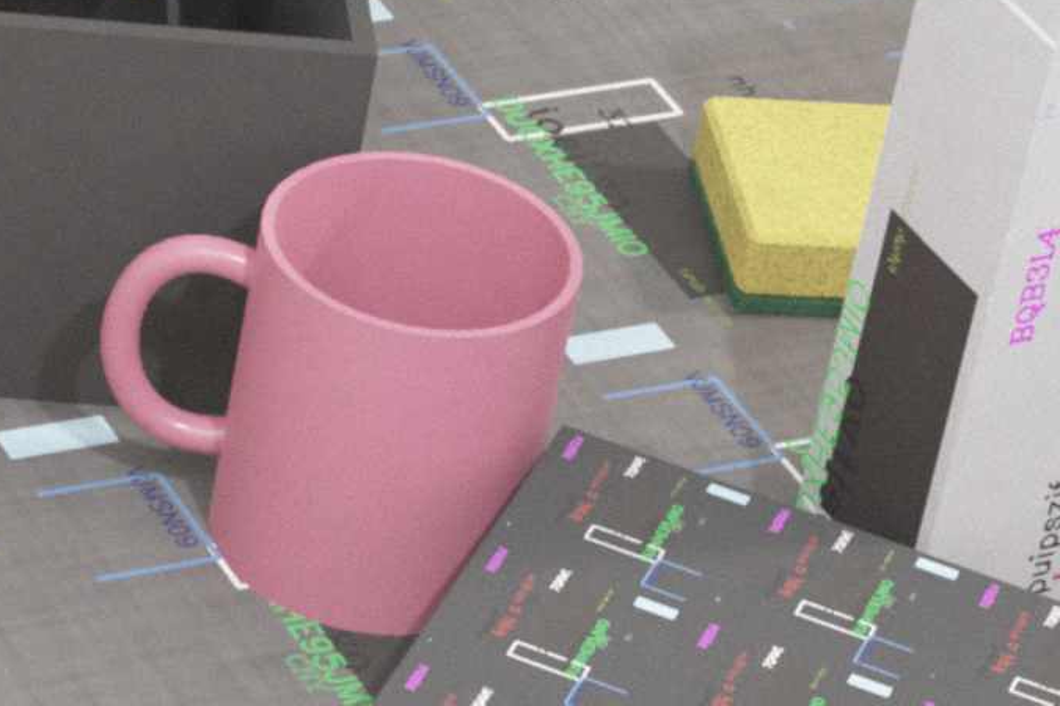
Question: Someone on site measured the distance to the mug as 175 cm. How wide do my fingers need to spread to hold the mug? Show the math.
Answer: Depth = 175.0 cm (as stated)
Endpoints: (169, 239), (523, 481)
Size in the image = sqrt((523 - 169)^2 + (481 - 239)^2) = 429 px
Focal length ≈ 6700 px
Physical size = depth * size in the image / focal length = 175.0 * 429 / 6700 = 11.2 cm
